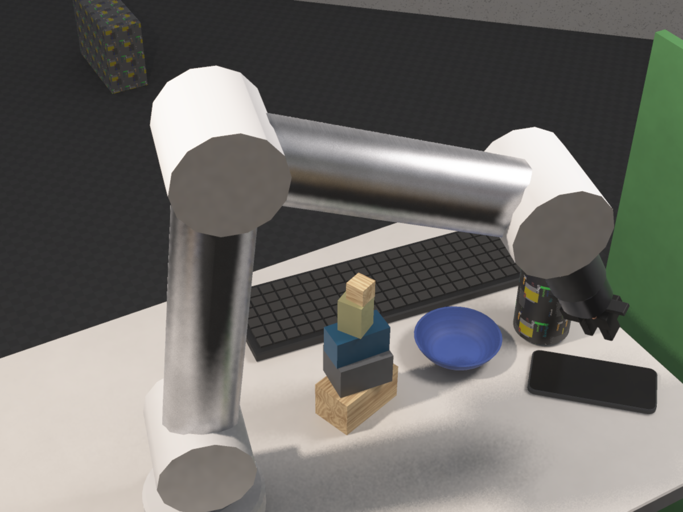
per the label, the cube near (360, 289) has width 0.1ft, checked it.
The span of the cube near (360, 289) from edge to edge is 0.1ft.
